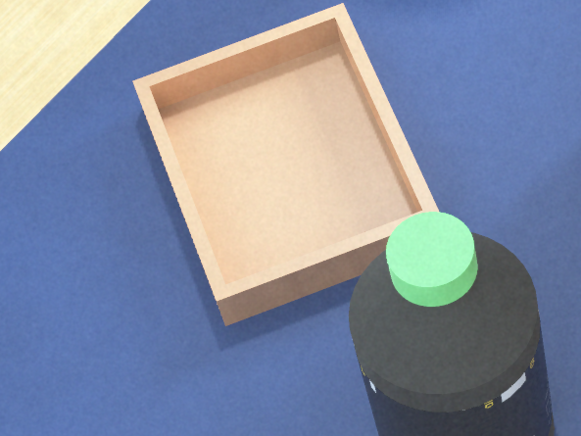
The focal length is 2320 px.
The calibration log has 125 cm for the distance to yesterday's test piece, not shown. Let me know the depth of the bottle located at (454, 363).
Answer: roughly 79.7 cm
